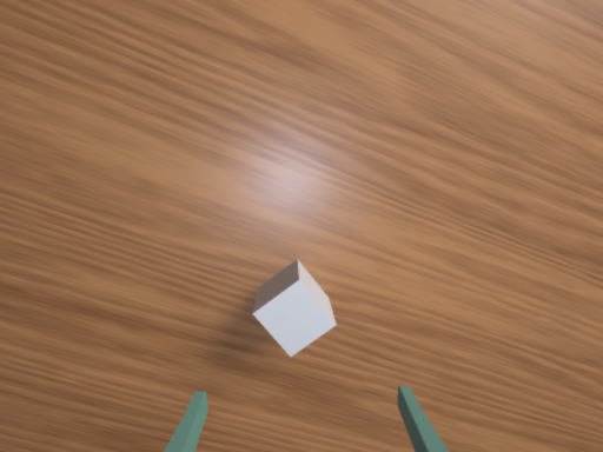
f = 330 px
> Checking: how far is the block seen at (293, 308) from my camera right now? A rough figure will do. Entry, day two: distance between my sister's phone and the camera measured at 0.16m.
0.19m
